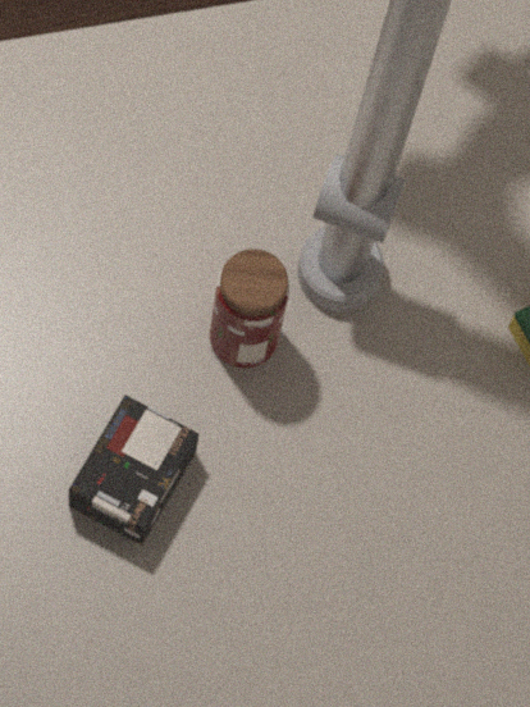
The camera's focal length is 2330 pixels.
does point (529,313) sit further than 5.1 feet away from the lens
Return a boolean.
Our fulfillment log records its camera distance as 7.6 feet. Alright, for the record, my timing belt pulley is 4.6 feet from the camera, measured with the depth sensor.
true

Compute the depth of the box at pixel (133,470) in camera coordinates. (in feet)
7.2 feet

